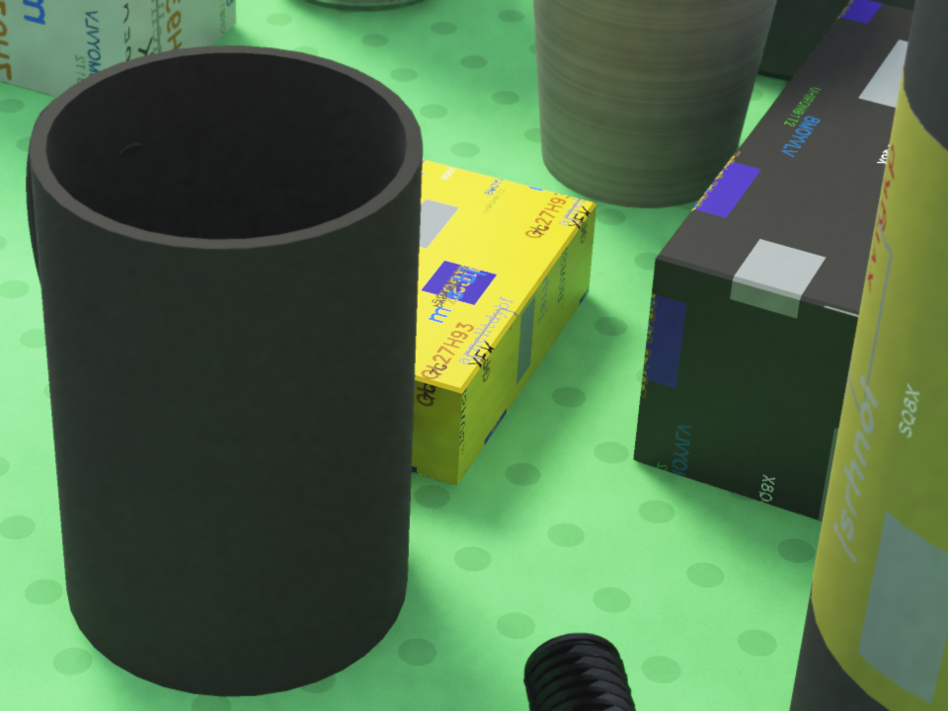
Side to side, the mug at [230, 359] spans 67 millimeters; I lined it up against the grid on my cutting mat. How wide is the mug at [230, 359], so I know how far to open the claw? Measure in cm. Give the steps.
True size = 6.7 cm (from the question)
Answer: 6.7 cm
